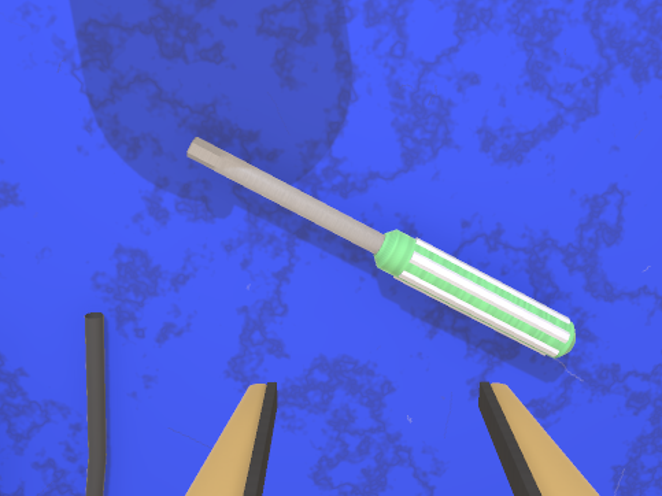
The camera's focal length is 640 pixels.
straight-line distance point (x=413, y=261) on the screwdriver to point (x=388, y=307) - 28 mm.
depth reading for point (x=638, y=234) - 225 mm.
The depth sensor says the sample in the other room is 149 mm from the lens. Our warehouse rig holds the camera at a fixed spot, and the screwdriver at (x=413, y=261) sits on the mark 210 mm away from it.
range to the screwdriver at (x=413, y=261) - 210 mm.
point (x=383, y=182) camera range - 219 mm.
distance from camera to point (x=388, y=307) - 231 mm.
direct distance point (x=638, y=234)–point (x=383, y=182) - 95 mm.
